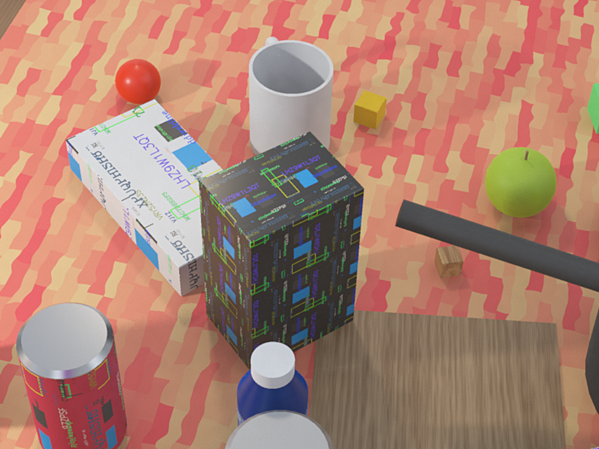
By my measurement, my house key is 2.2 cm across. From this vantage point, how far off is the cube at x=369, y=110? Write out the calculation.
True span ≈ 3.0 cm
Endpoints: (354, 104), (384, 114)
Span in the image = √((384 - 354)² + (114 - 104)²) = 32 px
Focal length ≈ 1270 px
Distance from the camera = focal length · true span / span in the image = 1270 · 3.0 / 32 = 119.1 cm
